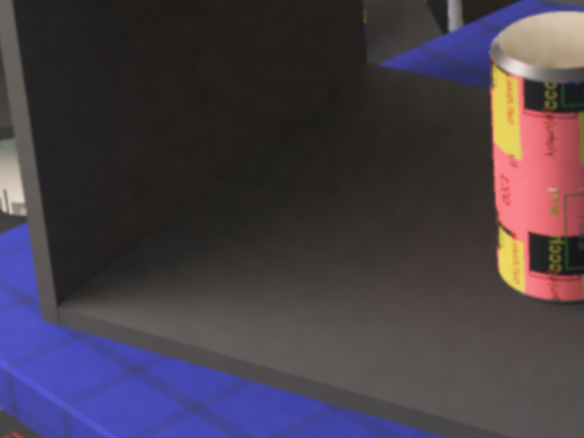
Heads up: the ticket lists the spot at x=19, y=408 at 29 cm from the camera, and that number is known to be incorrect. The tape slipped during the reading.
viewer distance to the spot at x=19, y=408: 116.8 cm.
